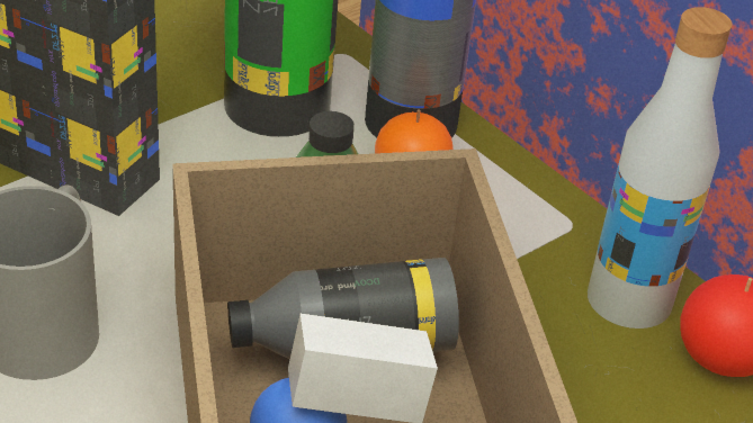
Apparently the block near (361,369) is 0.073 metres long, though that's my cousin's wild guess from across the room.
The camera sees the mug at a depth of 0.879 metres.
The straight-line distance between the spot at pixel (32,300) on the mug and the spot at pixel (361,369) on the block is 0.228 metres.
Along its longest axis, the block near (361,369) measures 0.081 metres.
